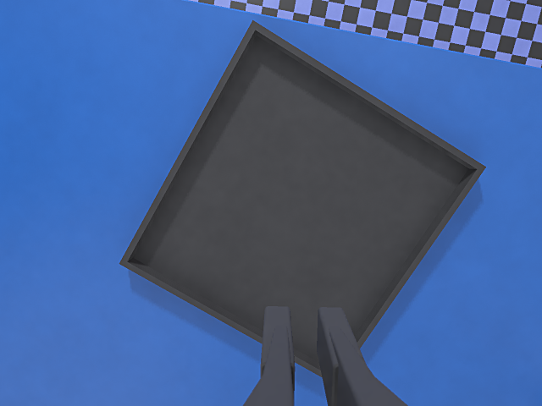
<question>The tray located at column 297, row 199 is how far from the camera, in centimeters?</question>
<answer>36.1</answer>
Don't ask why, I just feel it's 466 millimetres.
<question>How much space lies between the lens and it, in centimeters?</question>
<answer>36.1</answer>
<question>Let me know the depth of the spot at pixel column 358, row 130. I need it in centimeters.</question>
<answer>35</answer>
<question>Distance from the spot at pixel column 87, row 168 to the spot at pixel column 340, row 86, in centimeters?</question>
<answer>28</answer>
